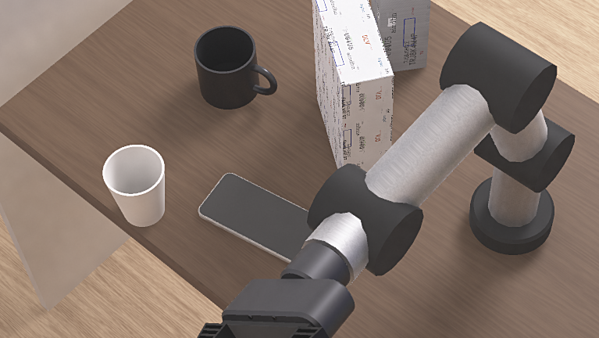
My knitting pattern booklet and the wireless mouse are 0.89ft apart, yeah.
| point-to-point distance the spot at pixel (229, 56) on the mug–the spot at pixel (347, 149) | 0.9ft. |
